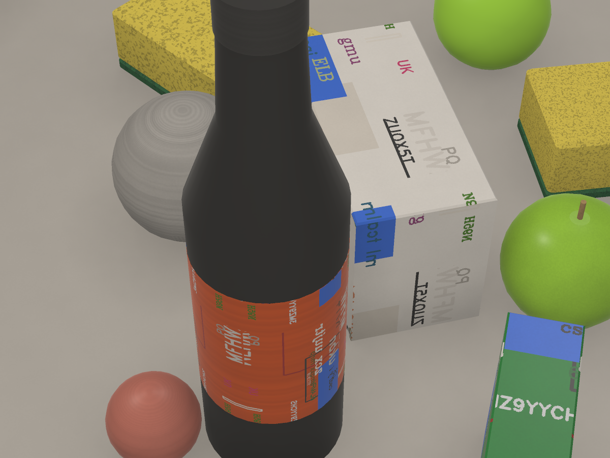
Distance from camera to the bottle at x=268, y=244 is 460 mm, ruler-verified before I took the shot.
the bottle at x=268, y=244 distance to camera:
460 mm
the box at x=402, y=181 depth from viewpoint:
583 mm
